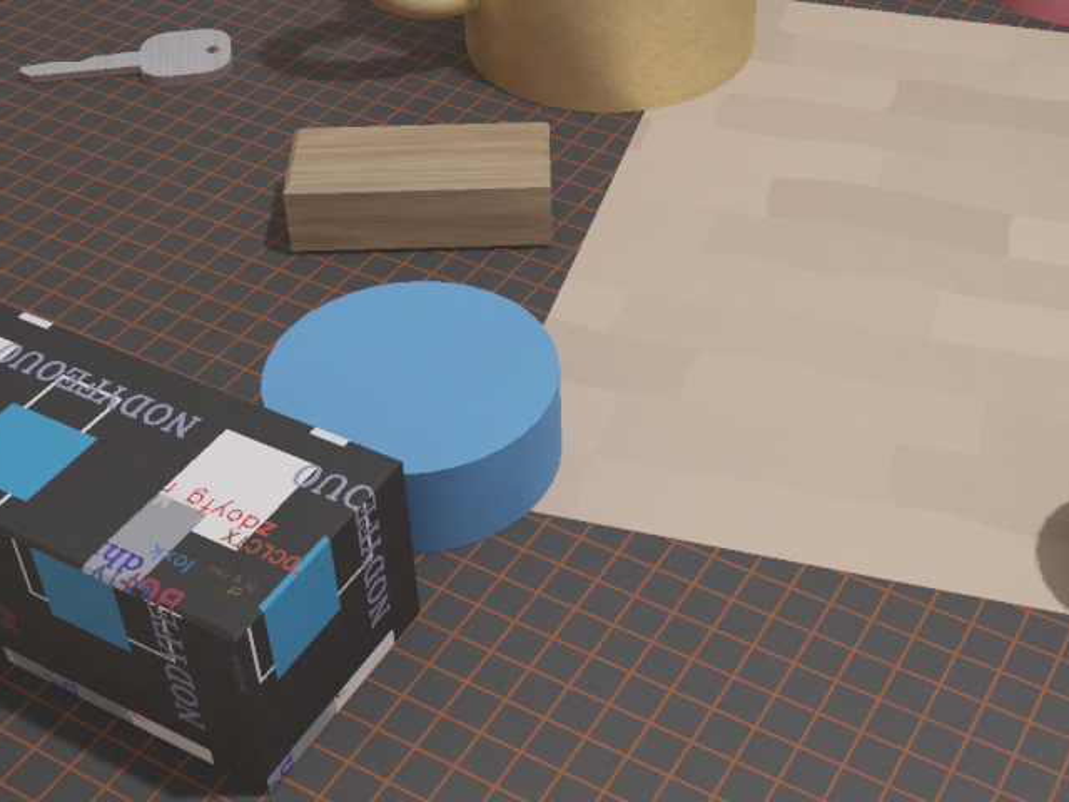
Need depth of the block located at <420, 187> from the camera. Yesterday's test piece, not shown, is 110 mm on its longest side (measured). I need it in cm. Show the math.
Physical size ≈ 6.1 cm
Endpoints: (284, 190), (550, 183)
Size in pixels = √((550 - 284)² + (190 - 183)²) = 266 px
Focal length ≈ 1620 px
Distance = focal length × physical size / size in pixels = 1620 × 6.1 / 266 = 37.2 cm
